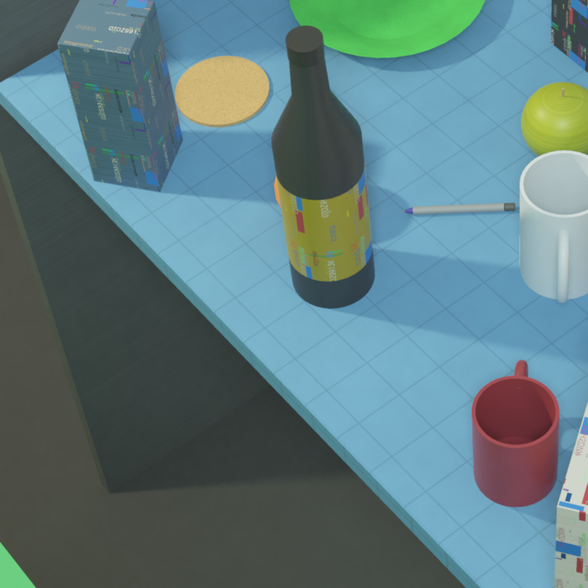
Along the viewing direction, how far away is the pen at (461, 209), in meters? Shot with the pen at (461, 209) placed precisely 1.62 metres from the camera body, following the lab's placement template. 1.62 metres.
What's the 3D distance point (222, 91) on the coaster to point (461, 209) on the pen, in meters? 0.26 metres.
